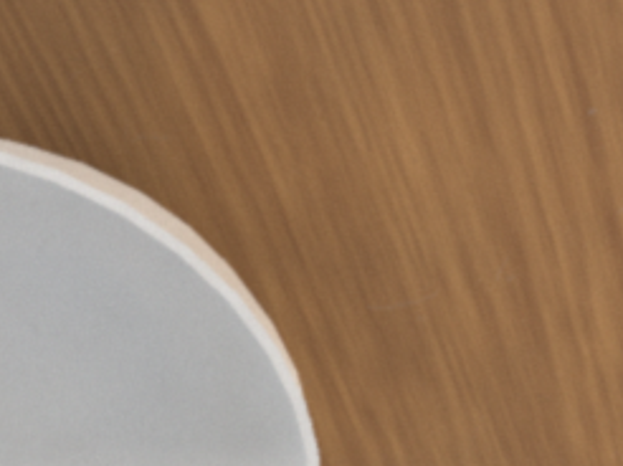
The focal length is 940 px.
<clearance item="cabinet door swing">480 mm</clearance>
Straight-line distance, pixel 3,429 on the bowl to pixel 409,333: 145 mm.
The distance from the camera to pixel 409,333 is 308 mm.
